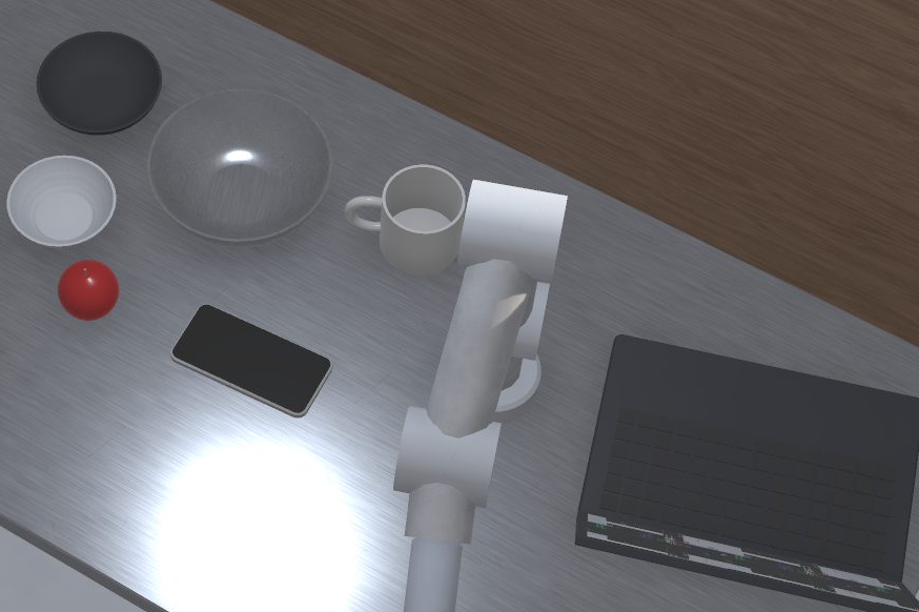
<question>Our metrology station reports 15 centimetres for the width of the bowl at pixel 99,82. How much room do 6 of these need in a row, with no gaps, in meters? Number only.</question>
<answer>0.9</answer>
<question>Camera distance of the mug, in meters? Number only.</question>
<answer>2.53</answer>
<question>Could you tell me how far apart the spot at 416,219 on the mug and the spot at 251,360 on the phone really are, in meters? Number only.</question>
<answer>0.27</answer>
